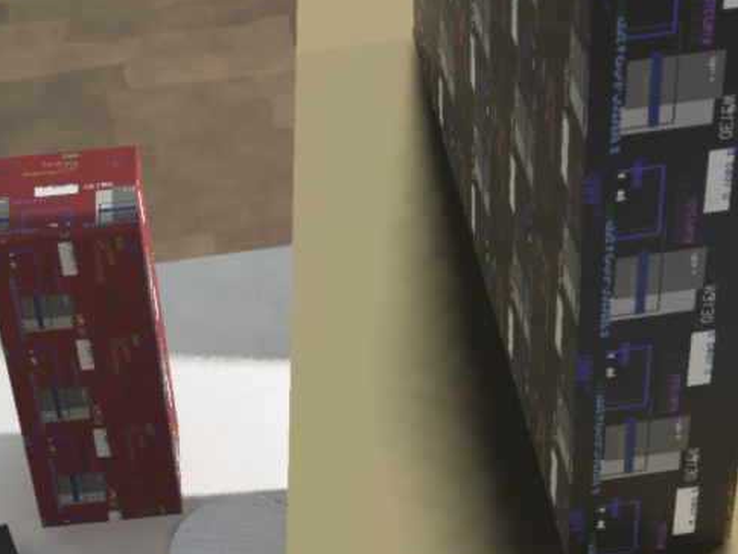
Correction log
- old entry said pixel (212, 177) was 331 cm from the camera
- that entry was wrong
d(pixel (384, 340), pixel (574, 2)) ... 22.6 cm
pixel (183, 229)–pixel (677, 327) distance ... 183.5 cm
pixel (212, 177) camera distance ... 244.7 cm
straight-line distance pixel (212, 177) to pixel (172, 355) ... 125 cm
